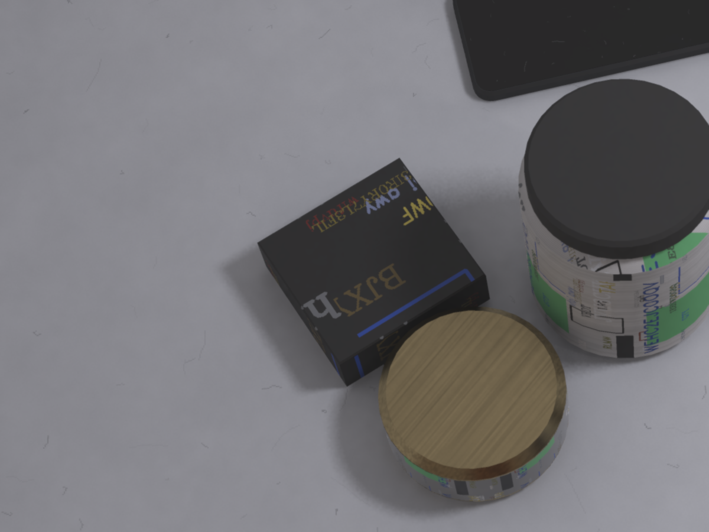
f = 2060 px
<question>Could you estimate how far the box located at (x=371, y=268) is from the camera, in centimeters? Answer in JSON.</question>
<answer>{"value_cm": 96.5}</answer>
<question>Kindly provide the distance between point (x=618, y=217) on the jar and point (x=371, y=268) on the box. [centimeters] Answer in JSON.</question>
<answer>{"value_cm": 14.7}</answer>
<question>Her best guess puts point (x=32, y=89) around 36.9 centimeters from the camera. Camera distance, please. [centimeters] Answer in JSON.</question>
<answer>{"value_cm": 106.8}</answer>
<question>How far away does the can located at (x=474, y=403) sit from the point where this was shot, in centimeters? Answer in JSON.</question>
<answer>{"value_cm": 91.9}</answer>
